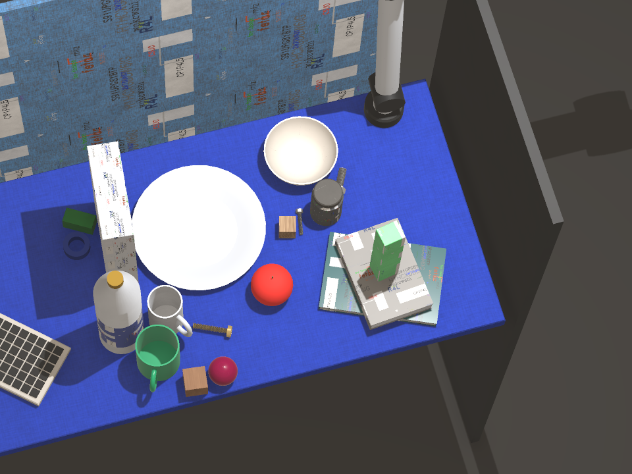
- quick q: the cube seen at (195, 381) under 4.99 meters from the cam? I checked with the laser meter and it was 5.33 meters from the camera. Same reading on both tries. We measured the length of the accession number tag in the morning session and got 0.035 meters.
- No
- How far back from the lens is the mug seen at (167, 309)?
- ~5.44 meters
